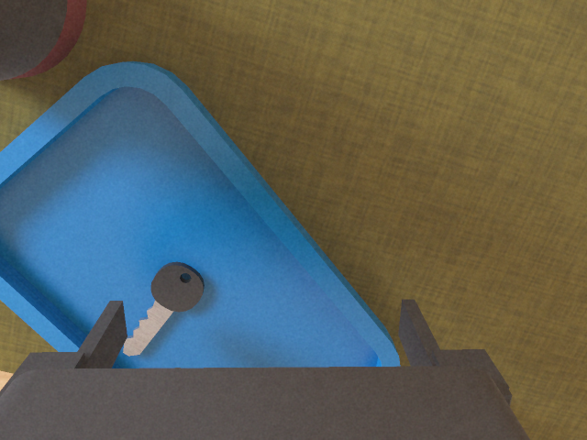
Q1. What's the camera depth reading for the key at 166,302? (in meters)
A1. 0.178 meters

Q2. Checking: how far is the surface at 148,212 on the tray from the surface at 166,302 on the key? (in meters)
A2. 0.035 meters

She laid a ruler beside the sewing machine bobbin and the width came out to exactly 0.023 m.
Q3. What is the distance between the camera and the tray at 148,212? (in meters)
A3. 0.169 meters

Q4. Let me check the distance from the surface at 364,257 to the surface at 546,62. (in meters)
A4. 0.089 meters

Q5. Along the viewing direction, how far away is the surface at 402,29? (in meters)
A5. 0.156 meters

